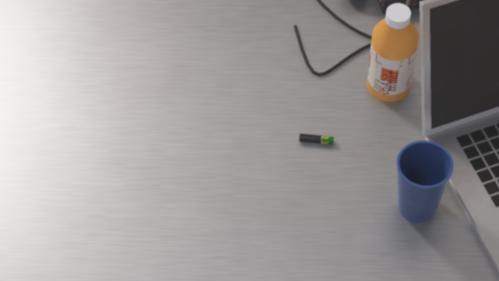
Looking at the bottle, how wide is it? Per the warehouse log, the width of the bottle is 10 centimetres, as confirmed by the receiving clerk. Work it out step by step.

True size = 10.0 cm (as stated)
So the width is 10.0 cm.
